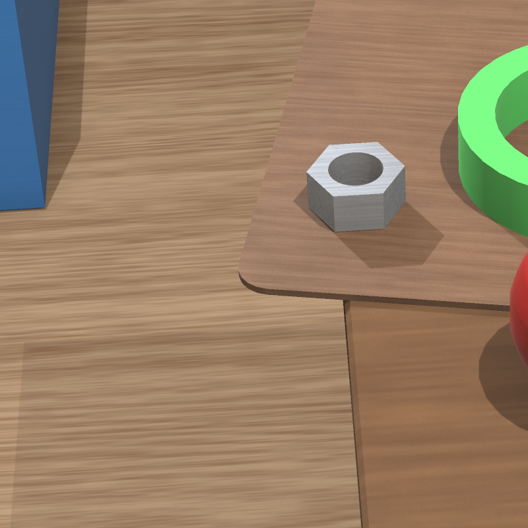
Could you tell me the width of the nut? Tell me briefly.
The nut: about 3.6 centimetres.
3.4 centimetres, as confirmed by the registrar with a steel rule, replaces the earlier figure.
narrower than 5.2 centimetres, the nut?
yes
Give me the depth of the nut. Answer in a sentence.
That's 84.5 centimetres.
